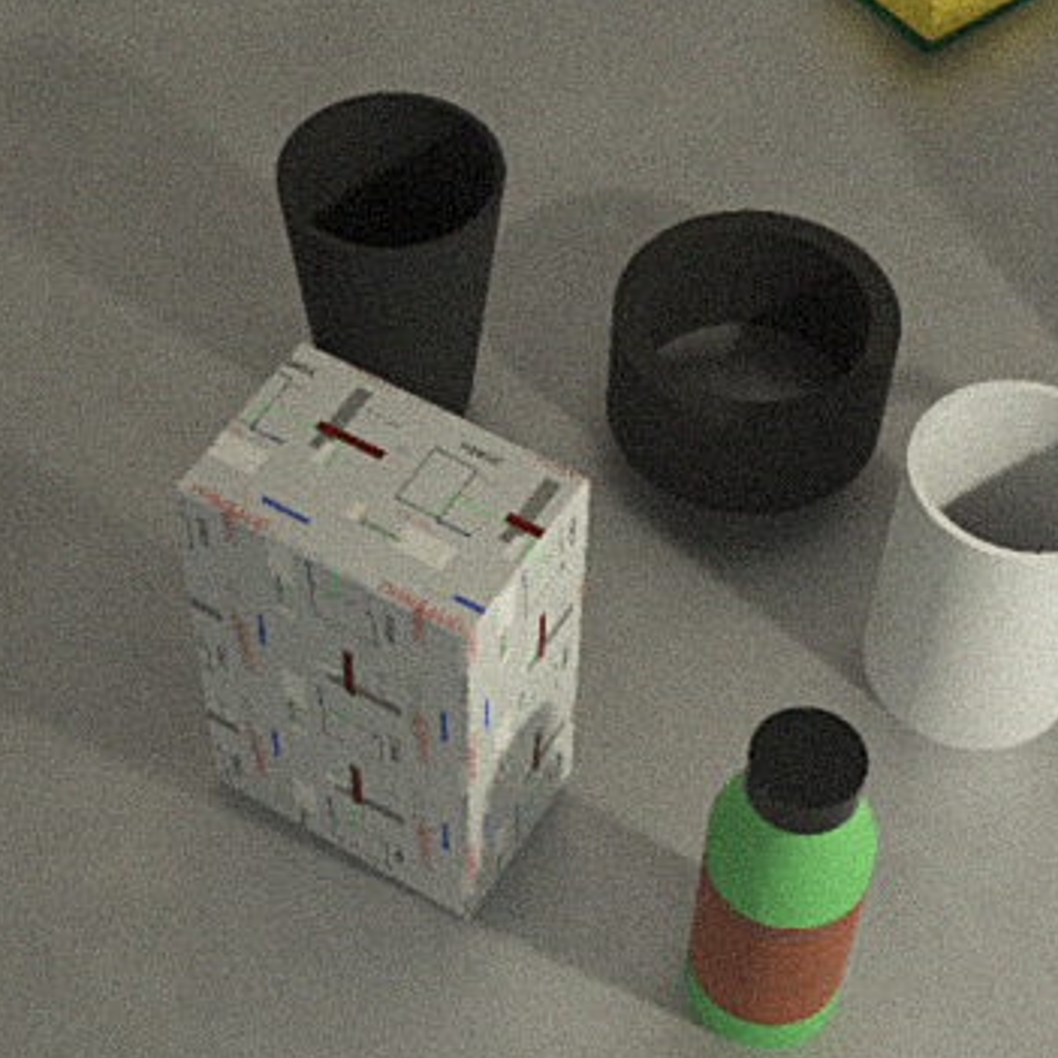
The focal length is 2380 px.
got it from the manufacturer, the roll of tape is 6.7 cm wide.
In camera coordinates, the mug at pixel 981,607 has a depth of 50 cm.
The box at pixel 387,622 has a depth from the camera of 44.5 cm.
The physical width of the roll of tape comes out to 6.7 cm.
